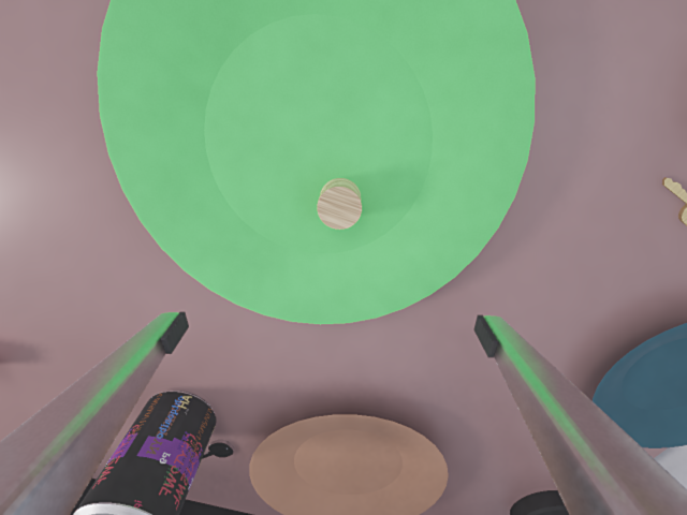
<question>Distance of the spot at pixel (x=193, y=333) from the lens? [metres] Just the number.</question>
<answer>0.3</answer>
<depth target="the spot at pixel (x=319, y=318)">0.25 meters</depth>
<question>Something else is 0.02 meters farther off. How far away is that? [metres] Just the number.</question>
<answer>0.27</answer>
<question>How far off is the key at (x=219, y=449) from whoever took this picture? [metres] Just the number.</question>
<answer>0.35</answer>
